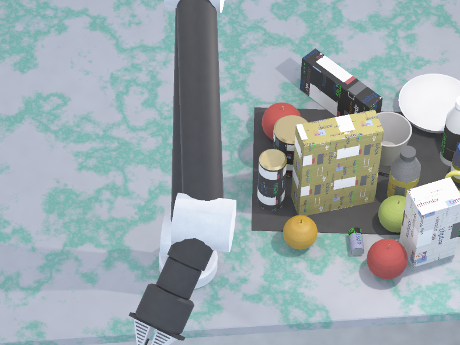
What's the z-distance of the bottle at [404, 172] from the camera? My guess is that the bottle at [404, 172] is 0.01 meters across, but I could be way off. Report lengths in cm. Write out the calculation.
Physical size ~ 5.7 cm
Edge pixels: (390, 170), (419, 175)
Size in the image = sqrt((419 - 390)**2 + (175 - 170)**2) = 29 px
Focal length ~ 1730 px
Distance = focal length * physical size / size in the image = 1730 * 5.7 / 29 = 340.0 cm
